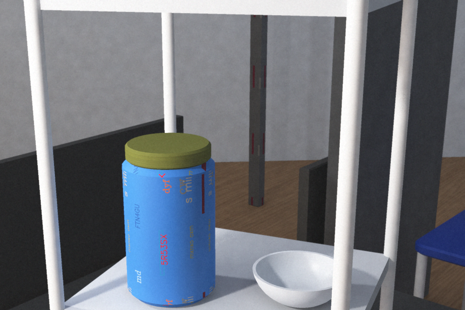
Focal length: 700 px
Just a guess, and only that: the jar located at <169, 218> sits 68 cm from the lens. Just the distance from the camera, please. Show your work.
Real size ≈ 8.3 cm
Edges: (124, 220), (214, 219)
Size in the image = √((214 - 124)² + (220 - 219)²) = 90 px
Depth = focal length × real size / size in the image = 700 × 8.3 / 90 = 64.6 cm
